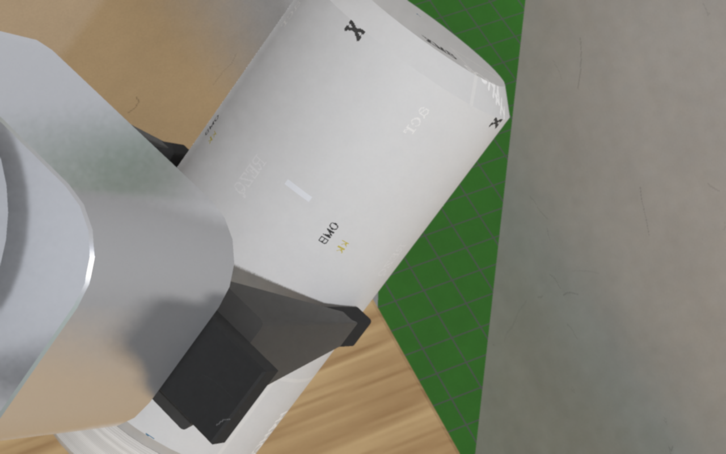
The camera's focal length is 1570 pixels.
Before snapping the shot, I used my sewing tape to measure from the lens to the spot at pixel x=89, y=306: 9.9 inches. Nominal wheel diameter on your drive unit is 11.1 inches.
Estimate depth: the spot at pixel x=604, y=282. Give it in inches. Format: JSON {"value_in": 26.1}
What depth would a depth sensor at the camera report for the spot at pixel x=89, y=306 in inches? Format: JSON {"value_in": 9.9}
